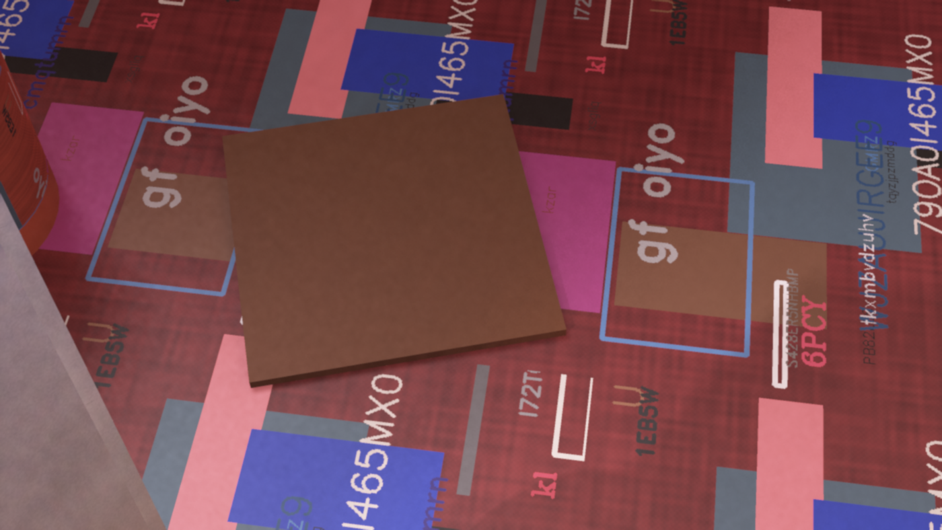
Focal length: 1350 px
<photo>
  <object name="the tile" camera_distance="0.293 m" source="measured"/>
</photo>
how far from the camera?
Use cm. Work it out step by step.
Depth ≈ 29.3 cm (given)
There's nothing to calculate: the depth is 29.3 cm.
